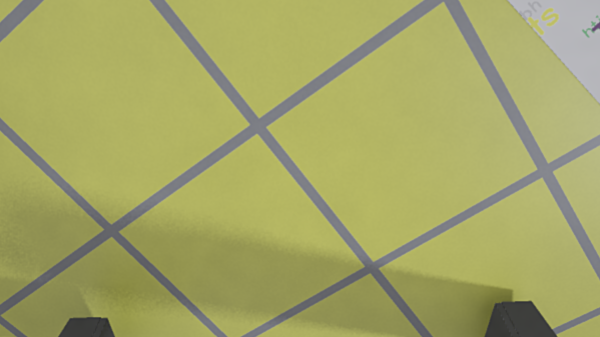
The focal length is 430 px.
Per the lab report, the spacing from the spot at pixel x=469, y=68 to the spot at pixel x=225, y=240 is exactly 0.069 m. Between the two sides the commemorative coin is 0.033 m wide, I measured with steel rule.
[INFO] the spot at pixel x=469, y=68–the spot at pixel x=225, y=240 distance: 0.069 m
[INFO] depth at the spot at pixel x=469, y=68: 0.089 m
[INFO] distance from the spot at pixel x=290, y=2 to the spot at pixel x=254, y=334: 0.087 m
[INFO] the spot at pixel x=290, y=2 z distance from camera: 0.085 m
